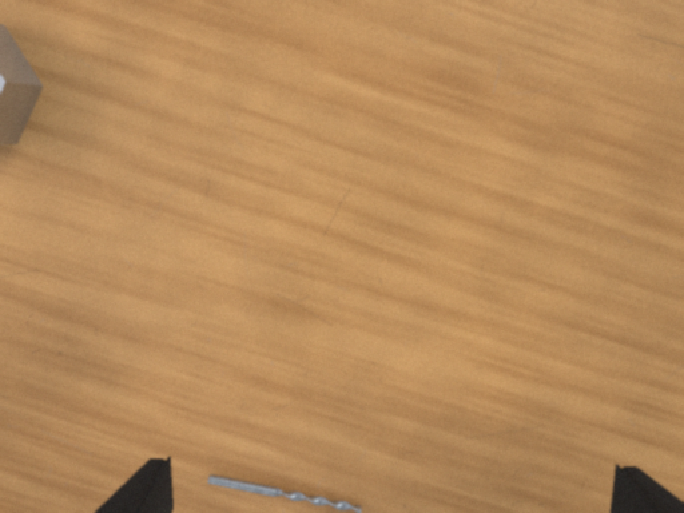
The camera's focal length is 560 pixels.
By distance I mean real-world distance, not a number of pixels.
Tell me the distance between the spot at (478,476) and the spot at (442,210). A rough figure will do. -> Approximately 9 centimeters
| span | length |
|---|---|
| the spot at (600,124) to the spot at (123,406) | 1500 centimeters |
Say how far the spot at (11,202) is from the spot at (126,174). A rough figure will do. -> Approximately 4 centimeters
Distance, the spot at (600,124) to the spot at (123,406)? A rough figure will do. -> I think there's been a mix-up: it looks like 16 centimeters, not 1500 centimeters.
